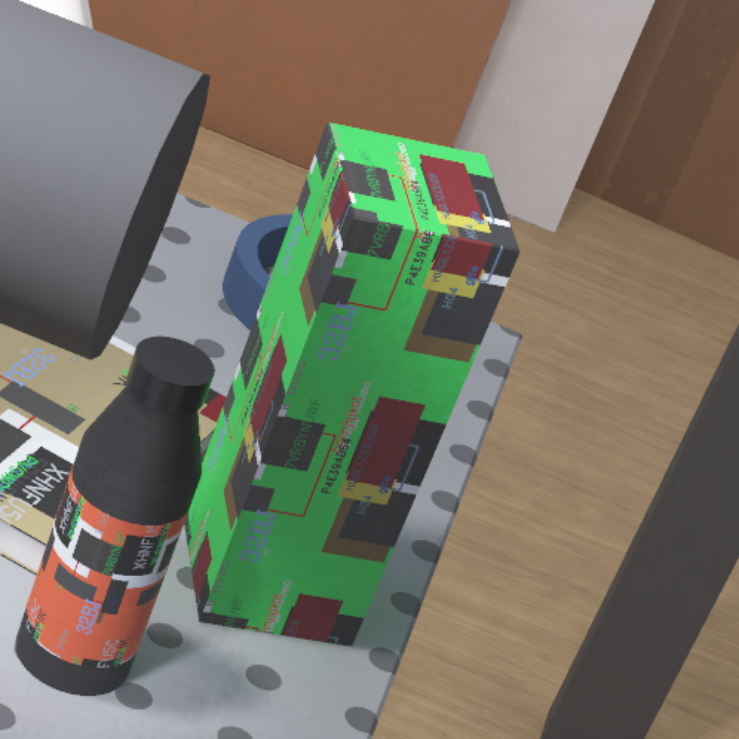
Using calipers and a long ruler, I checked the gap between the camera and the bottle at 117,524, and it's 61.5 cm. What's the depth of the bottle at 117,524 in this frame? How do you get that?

Depth ≈ 61.5 cm (given)
No estimate is needed, so the answer is 61.5 cm.
